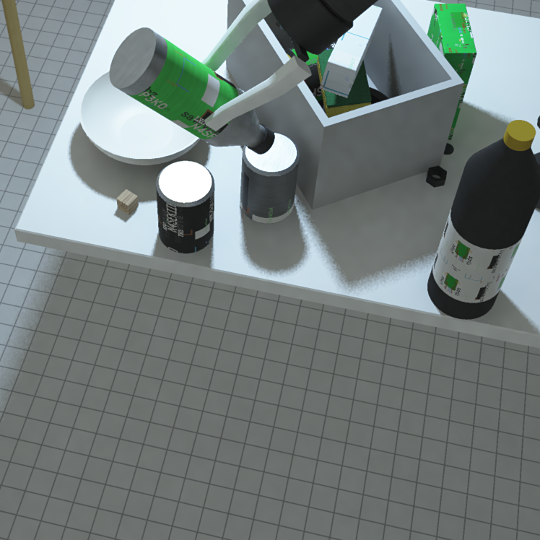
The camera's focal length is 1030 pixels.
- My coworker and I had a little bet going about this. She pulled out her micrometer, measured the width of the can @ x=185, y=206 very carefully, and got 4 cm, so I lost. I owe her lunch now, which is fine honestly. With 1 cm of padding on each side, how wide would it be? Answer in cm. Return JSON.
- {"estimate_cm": 6}
